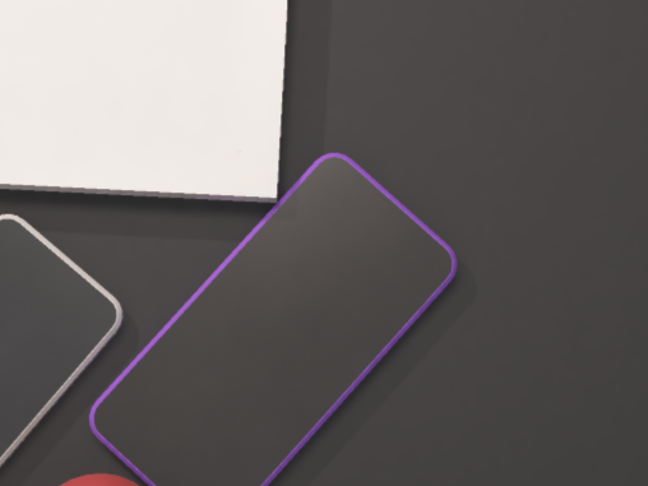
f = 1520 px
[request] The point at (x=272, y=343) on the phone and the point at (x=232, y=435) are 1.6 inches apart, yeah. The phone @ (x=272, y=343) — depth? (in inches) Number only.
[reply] 24.5
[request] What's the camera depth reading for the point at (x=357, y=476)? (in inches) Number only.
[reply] 24.6
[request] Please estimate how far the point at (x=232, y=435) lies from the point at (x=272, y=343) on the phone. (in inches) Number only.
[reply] 1.6
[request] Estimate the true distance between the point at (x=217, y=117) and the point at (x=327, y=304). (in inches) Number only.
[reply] 3.6
